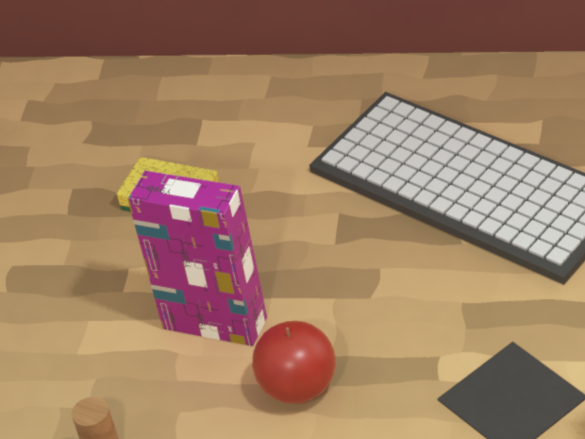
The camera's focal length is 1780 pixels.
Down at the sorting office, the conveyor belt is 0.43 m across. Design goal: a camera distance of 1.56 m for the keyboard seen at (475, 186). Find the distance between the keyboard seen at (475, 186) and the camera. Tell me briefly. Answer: 1.73 m from the camera.
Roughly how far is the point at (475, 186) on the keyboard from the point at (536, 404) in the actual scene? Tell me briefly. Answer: Looks like 0.27 m.
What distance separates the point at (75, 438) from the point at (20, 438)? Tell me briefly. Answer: Around 0.05 m, point to point.
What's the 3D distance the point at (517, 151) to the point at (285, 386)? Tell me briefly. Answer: Just about 0.38 m.
